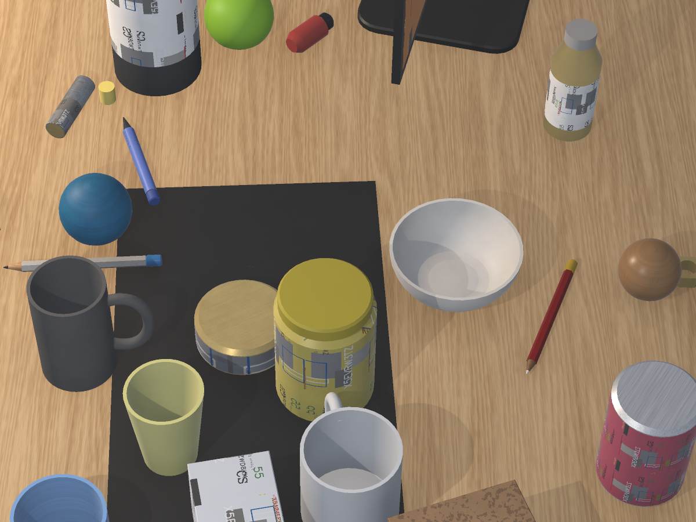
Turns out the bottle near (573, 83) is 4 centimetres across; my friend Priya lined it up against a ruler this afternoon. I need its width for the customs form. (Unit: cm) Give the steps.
Physical size ≈ 4.0 cm (your figure)
Answer: 4.0 cm
